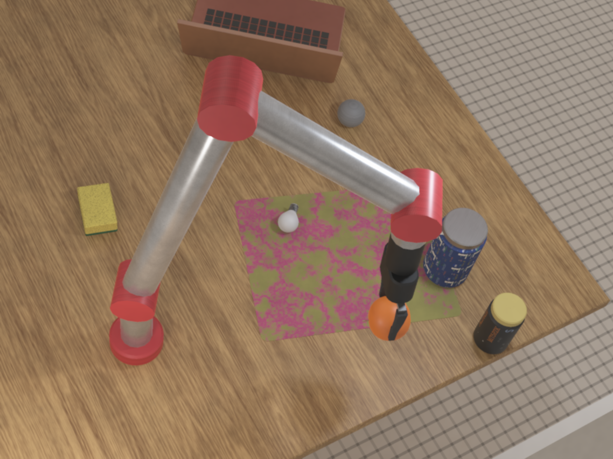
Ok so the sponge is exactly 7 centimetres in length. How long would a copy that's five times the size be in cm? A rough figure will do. 35 centimetres
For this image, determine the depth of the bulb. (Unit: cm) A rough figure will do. approximately 147 centimetres
